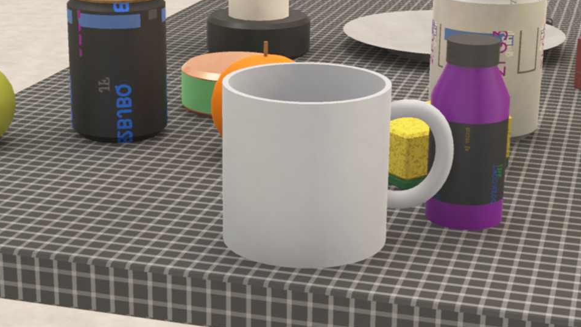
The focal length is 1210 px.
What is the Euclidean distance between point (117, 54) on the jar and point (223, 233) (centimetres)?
20.3

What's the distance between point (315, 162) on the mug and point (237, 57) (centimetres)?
34.2

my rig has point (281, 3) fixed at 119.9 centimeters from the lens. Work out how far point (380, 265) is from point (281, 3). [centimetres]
54.3

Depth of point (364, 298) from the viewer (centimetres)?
66.5

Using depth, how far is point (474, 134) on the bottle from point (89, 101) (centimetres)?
31.7

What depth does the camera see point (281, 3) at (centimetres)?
119.9

